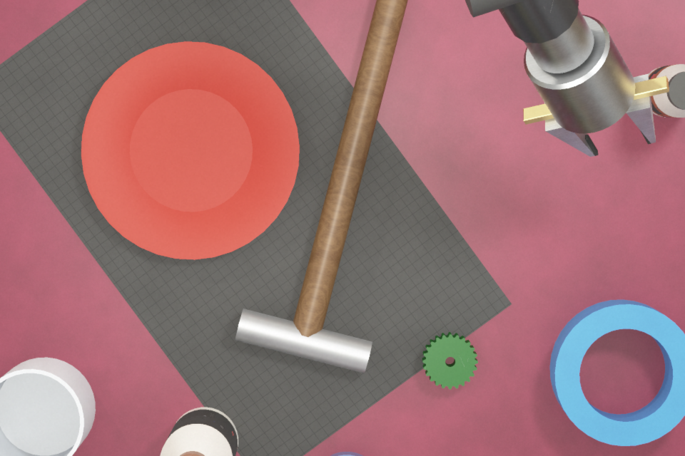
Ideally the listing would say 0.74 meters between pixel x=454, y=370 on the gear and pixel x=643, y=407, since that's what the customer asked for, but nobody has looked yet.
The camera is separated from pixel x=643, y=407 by 2 meters.
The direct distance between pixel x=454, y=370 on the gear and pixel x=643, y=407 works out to 0.16 meters.
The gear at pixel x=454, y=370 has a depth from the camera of 1.98 meters.
